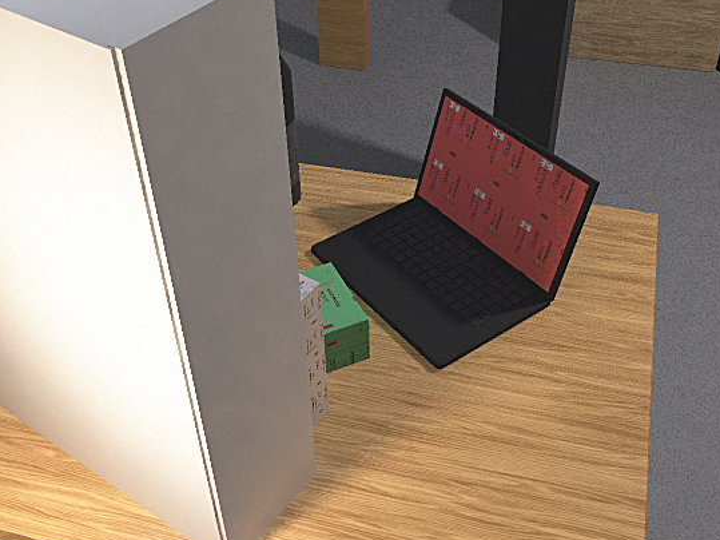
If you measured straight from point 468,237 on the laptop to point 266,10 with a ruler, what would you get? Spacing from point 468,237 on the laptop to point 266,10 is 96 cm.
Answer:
96 cm
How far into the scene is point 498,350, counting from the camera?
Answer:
approximately 154.5 cm
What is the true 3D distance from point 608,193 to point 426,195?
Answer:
approximately 184.8 cm
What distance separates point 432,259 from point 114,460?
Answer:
approximately 70.4 cm
